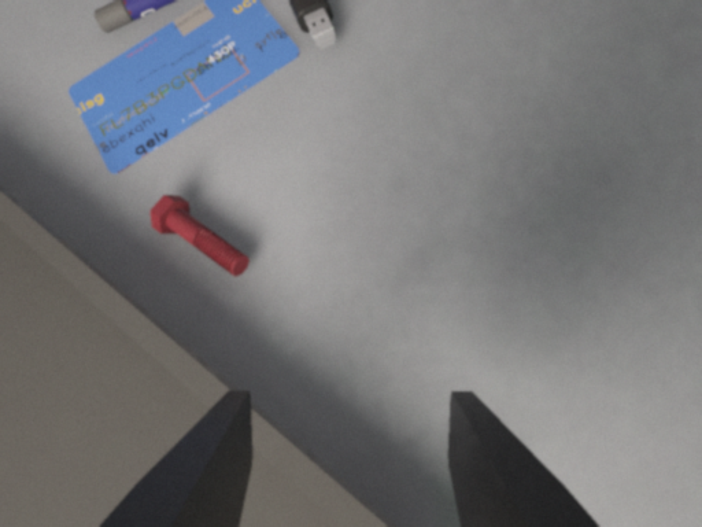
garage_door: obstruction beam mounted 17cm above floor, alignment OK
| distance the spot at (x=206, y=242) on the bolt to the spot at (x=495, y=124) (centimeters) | 10 |
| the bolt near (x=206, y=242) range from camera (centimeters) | 21 |
